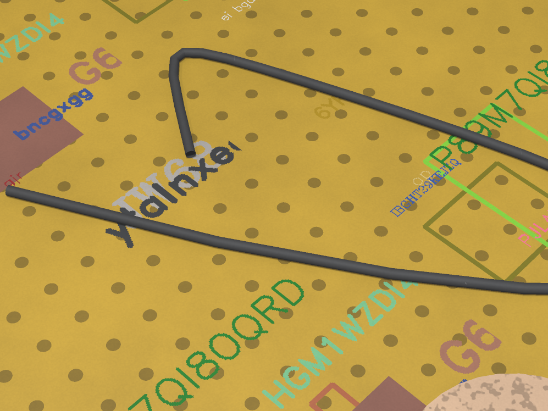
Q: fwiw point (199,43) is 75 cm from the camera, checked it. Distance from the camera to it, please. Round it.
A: 75 cm.
